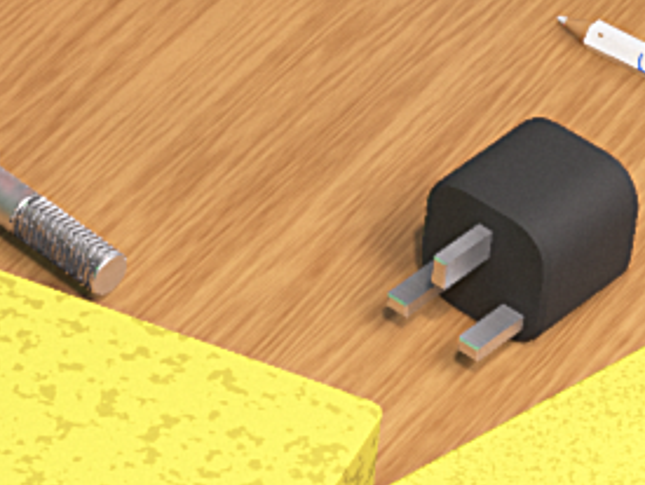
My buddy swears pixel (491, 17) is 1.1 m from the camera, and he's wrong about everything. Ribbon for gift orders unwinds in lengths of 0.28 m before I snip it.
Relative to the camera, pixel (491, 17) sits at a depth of 1.3 m.
